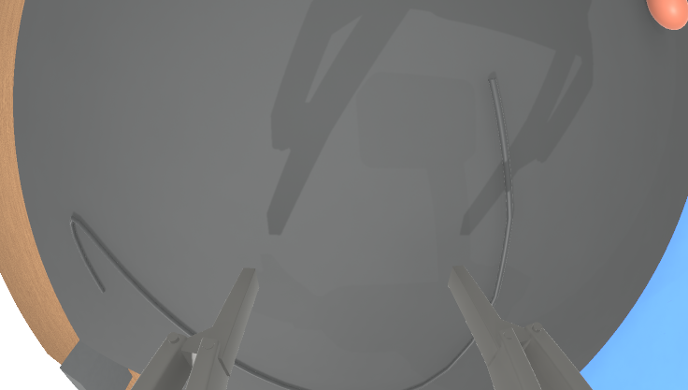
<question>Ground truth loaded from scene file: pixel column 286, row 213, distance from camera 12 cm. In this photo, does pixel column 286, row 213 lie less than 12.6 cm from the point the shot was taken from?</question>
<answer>Yes.</answer>
